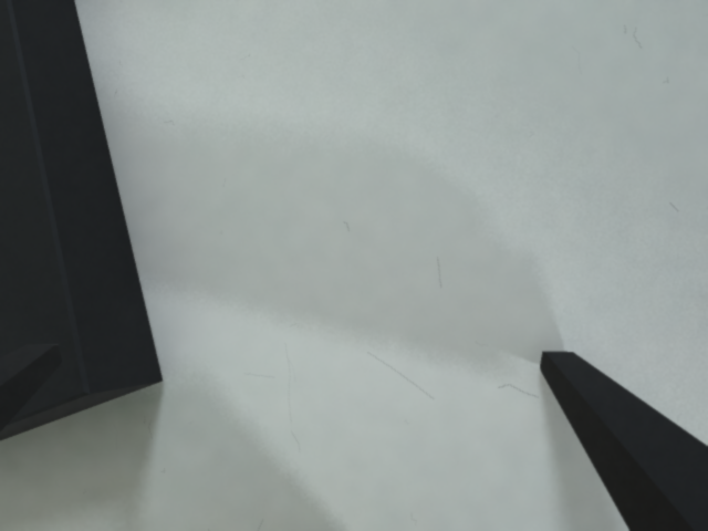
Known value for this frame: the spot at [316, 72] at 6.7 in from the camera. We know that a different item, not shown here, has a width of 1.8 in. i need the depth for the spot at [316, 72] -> 6.7 in
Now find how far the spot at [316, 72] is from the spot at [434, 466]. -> about 5.3 in
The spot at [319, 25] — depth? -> about 6.8 in
